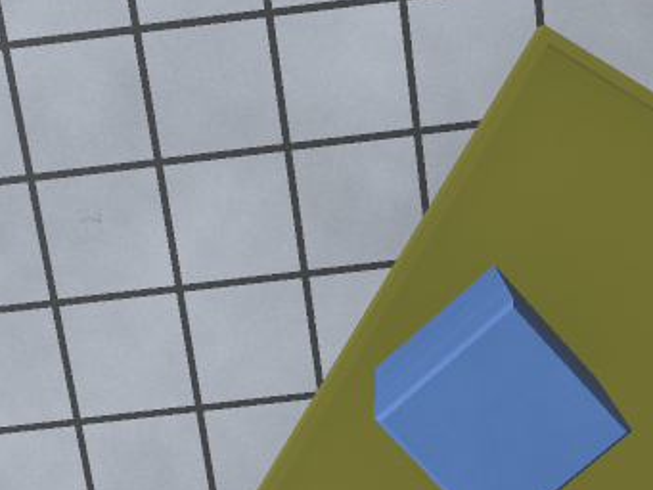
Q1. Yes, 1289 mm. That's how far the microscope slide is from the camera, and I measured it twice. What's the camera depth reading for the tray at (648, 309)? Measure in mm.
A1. ~264 mm

